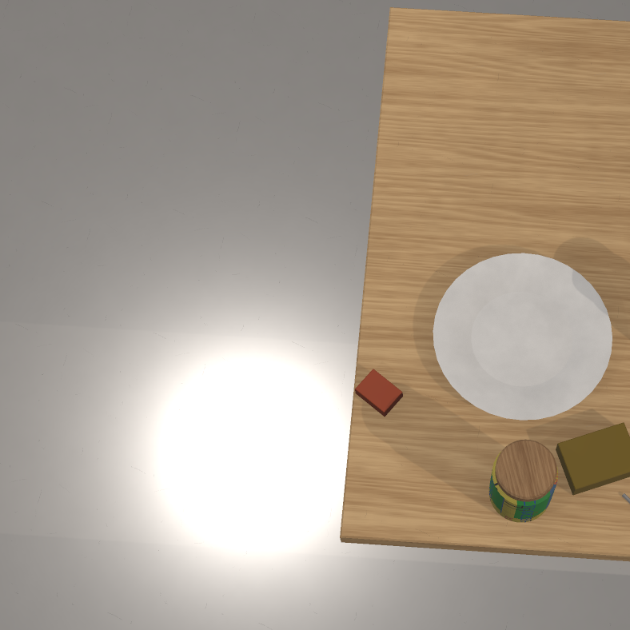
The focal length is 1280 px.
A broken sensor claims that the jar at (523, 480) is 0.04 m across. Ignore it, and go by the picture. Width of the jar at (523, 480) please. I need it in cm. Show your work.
Distance ≈ 135.1 cm
Edge pixels: (492, 473), (554, 488)
Size in pixels = √((554 − 492)² + (488 − 473)²) = 64 px
Real size = distance × size in pixels ÷ focal length = 135.1 × 64 ÷ 1280 = 6.8 cm
